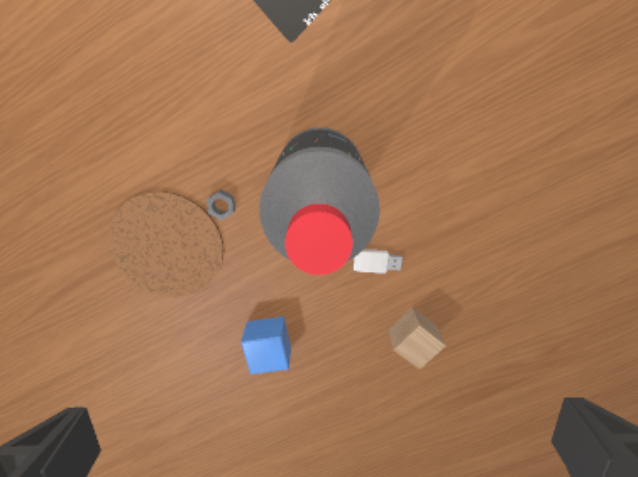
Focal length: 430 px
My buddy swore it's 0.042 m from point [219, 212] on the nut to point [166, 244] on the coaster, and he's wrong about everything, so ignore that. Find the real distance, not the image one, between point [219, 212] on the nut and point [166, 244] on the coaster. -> roughly 0.054 m
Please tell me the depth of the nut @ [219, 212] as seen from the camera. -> roughly 0.342 m
